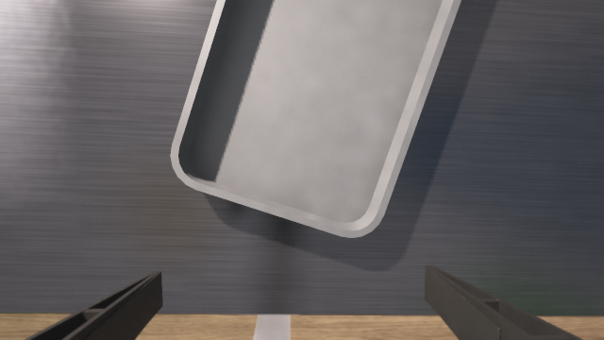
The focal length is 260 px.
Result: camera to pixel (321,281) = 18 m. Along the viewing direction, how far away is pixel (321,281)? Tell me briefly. I think there's been a mix-up: it looks like 18.2 centimetres, not 18 m.
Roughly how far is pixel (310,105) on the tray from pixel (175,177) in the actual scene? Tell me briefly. They're about 10 centimetres apart.
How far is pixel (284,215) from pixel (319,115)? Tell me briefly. I'd say 6.8 centimetres.
